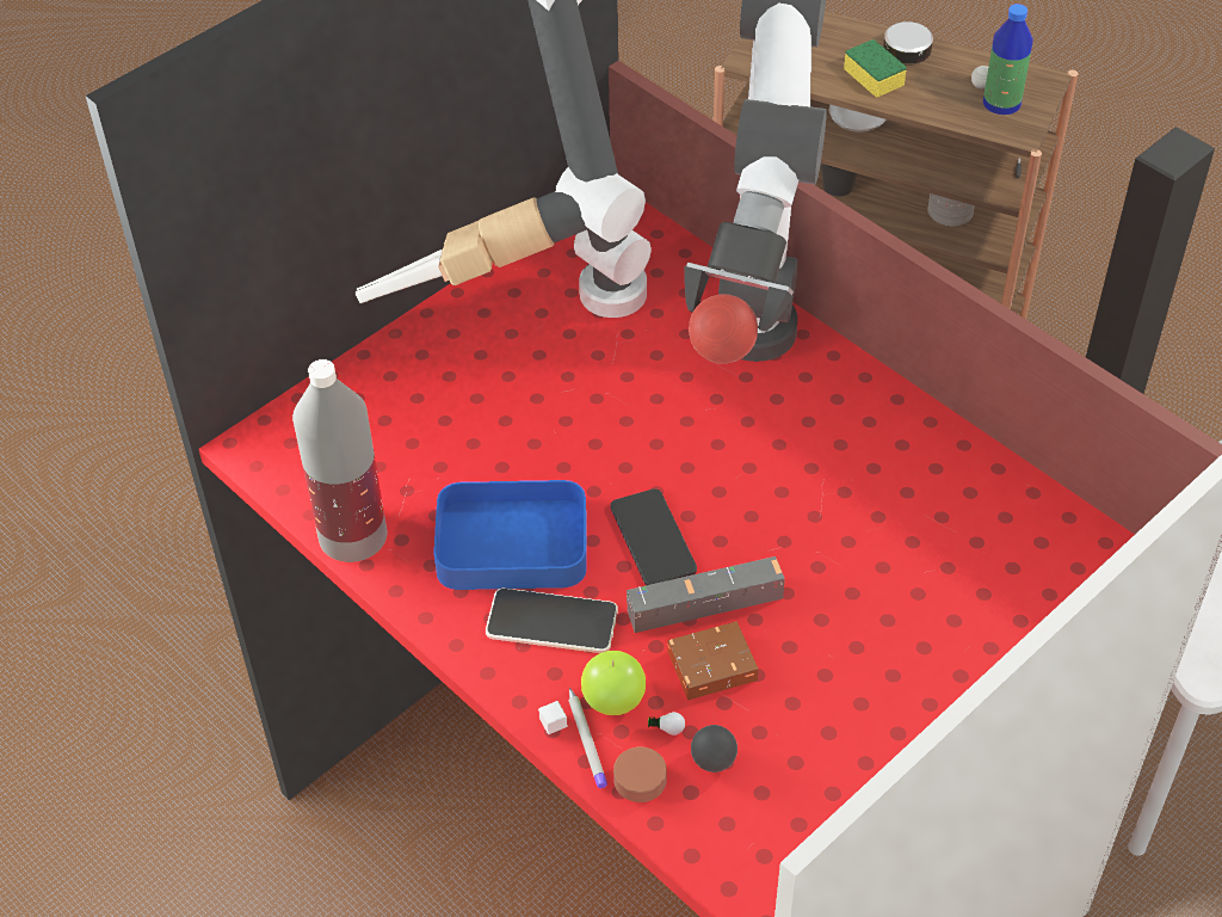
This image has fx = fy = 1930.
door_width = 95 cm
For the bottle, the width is 9 cm.
